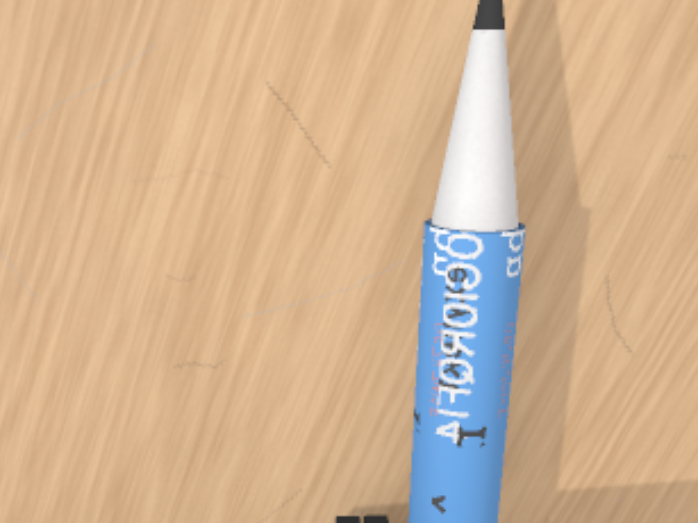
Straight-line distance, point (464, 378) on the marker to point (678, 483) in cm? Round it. 5 centimeters
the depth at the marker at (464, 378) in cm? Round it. 11 centimeters
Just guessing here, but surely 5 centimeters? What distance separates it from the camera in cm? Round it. 11 centimeters
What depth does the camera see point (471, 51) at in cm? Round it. 11 centimeters
